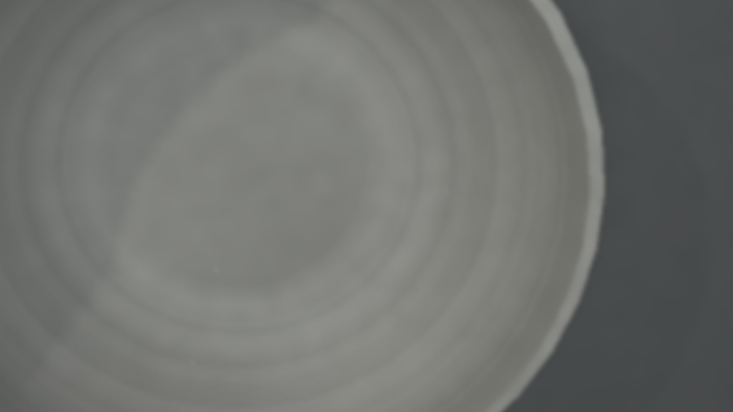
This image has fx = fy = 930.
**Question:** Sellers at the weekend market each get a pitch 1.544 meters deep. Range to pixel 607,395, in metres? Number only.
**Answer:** 0.281

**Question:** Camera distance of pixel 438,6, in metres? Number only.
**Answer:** 0.211

